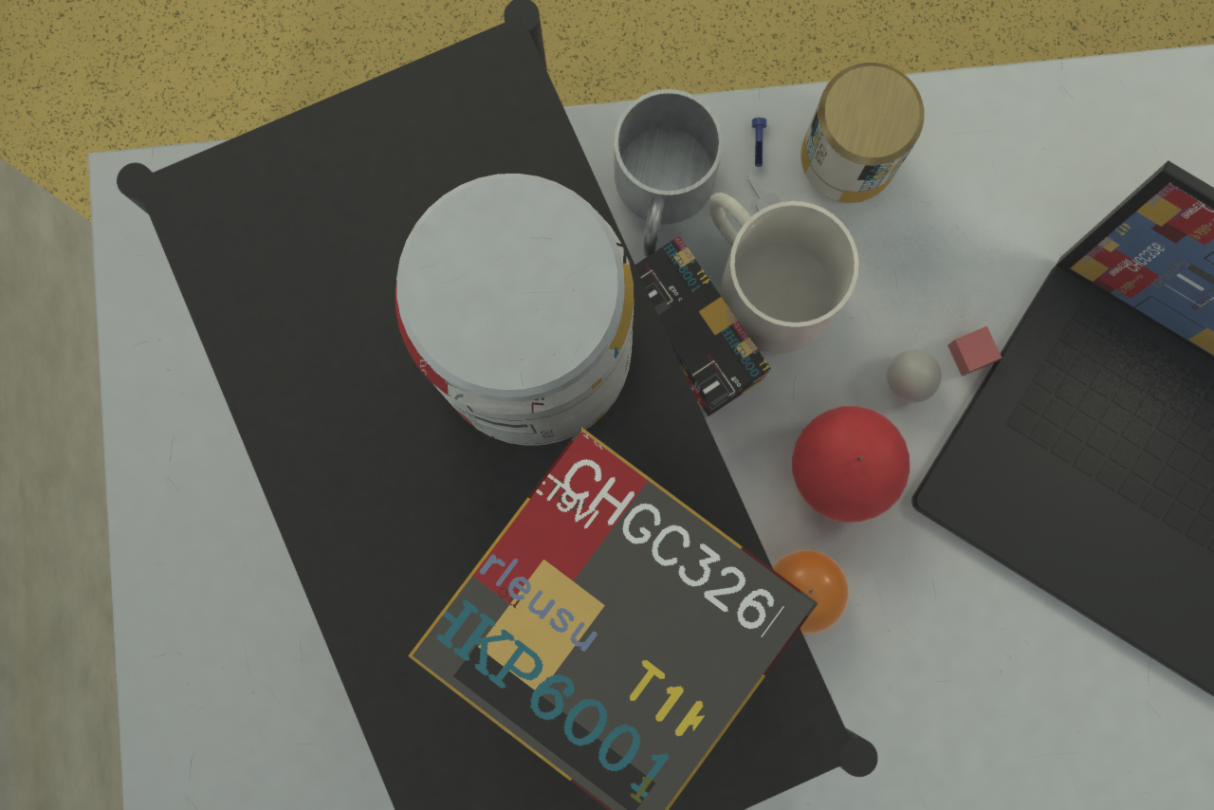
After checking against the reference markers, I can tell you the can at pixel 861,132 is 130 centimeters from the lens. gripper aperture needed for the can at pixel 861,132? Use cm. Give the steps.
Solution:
Distance from the camera ≈ 130.0 cm (given)
Endpoints: (817, 106), (905, 159)
Span in pixels = sqrt((905 - 817)^2 + (159 - 106)^2) = 103 px
Focal length ≈ 1500 px
True span = distance from the camera * span in pixels / focal length = 130.0 * 103 / 1500 = 8.9 cm
